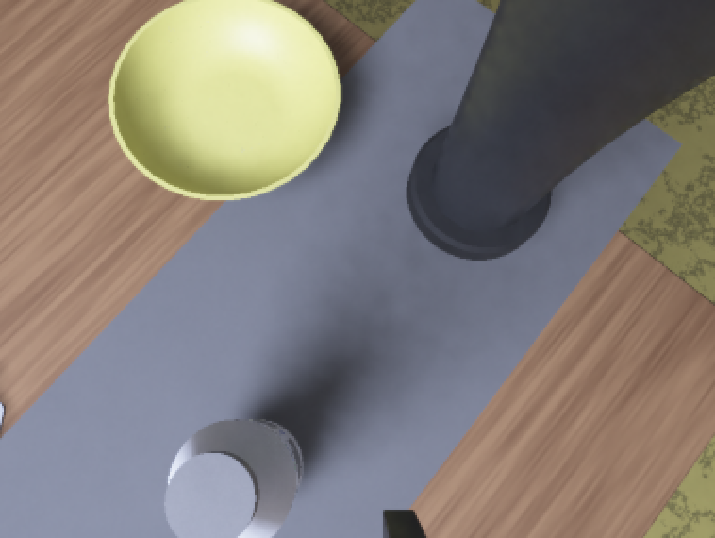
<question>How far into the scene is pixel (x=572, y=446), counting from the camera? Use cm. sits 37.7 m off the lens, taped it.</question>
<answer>It looks closer to 37.7cm, so I'd double-check that 37.7 m.</answer>
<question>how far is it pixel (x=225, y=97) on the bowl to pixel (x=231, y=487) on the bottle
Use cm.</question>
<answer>28.5cm</answer>
